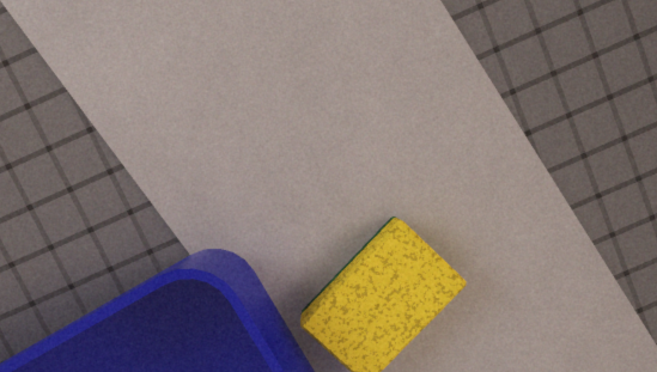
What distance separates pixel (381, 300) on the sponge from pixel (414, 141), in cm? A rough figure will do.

10 cm

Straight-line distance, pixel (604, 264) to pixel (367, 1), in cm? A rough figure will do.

22 cm

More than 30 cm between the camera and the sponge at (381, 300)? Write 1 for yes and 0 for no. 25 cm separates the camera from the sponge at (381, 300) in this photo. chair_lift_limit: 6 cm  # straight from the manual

0

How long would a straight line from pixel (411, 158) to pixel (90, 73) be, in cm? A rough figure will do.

20 cm

